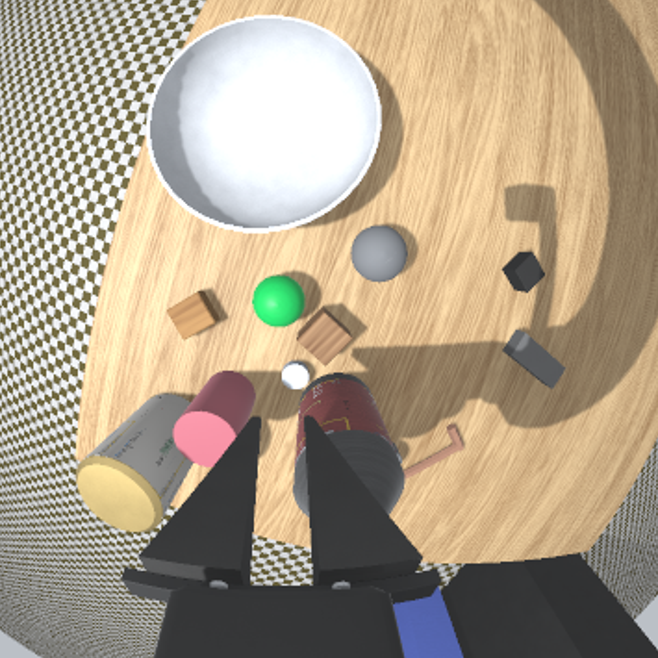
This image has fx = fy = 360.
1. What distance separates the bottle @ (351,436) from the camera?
19.8 cm
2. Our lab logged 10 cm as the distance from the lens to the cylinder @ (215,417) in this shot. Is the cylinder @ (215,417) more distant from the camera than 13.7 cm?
no
